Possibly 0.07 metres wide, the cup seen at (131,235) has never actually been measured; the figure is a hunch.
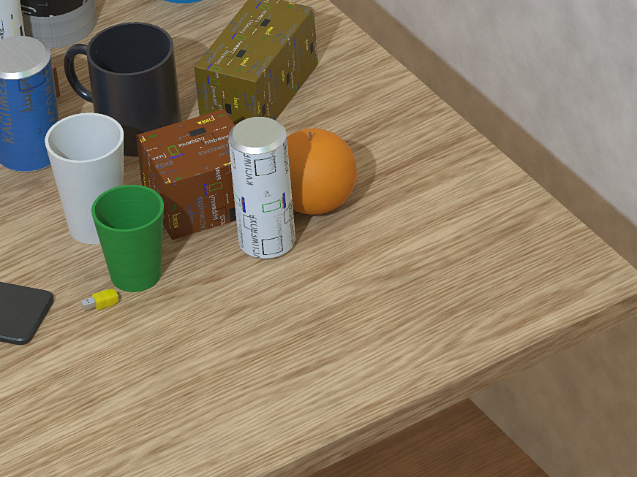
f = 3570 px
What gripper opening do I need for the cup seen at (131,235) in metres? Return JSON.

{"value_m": 0.06}

